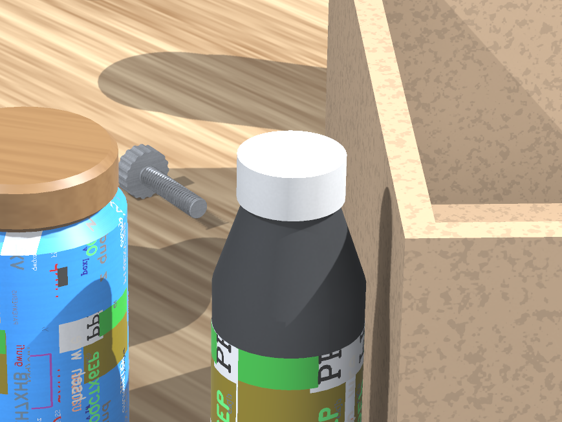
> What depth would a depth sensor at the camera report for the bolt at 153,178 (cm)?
The camera is 96.2 centimetres from the bolt at 153,178.
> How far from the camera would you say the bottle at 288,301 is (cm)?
Depth: 71.2 centimetres.
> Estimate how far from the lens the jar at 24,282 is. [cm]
73.7 centimetres.
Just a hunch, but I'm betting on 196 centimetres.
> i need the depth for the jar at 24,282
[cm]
The jar at 24,282 sits about 73.7 centimetres away.
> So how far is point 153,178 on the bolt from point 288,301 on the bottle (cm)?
~25.7 centimetres
